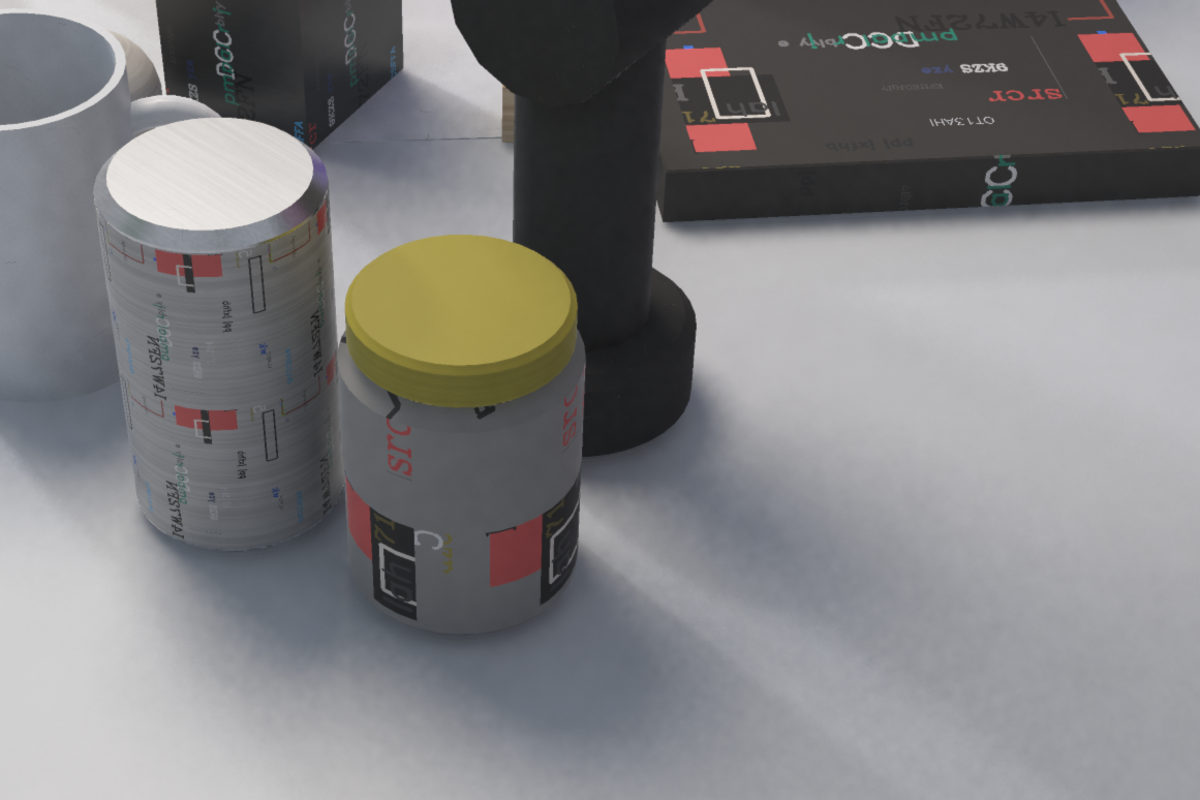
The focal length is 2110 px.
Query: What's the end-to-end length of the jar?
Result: The overall length of the jar works out to 11.8 cm.
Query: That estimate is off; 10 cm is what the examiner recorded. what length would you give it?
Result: The overall length of the jar works out to 10 cm.
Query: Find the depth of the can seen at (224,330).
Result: In camera coordinates, the can seen at (224,330) has a depth of 50.8 cm.
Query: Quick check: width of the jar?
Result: The jar measures 5.8 cm across.
